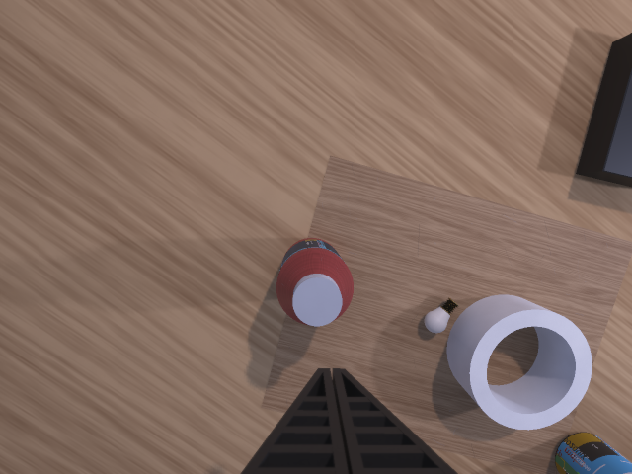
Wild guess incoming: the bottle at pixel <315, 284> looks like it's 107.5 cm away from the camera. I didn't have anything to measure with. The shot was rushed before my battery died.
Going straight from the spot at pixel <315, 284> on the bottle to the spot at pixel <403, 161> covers 16.8 cm.
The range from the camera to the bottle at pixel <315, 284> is 22 cm.
